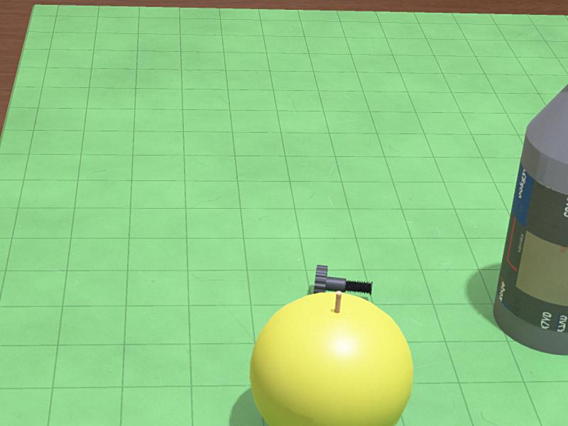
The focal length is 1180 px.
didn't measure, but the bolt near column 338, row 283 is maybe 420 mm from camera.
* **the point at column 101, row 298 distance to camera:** 631 mm
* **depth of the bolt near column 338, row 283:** 634 mm
